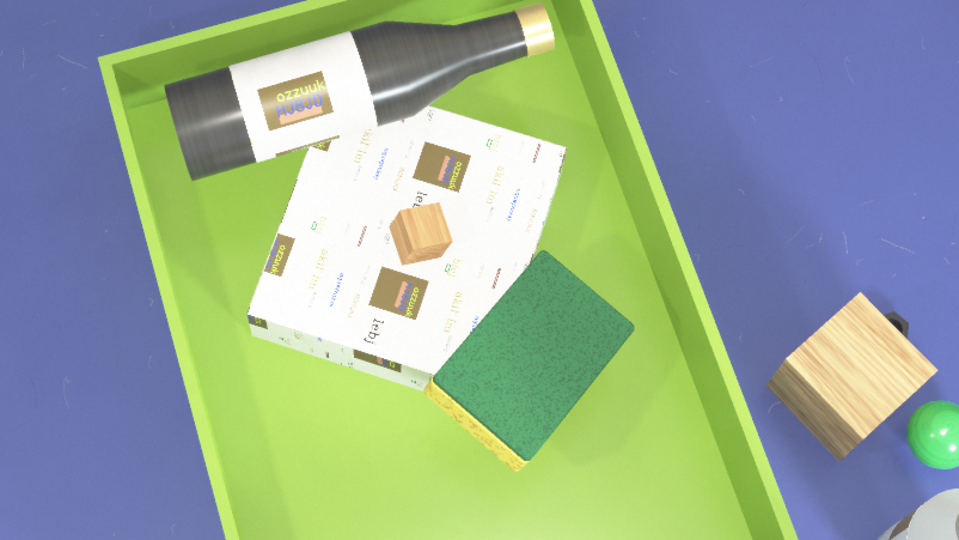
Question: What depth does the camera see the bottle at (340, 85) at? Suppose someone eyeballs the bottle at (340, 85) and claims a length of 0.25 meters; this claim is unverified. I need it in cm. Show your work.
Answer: Physical span ≈ 23.1 cm
Edge pixels: (177, 133), (550, 24)
Span in pixels = √((550 − 177)² + (133 − 24)²) = 389 px
Focal length ≈ 1880 px
Depth = focal length × physical span ÷ span in pixels = 1880 × 23.1 ÷ 389 = 111.6 cm
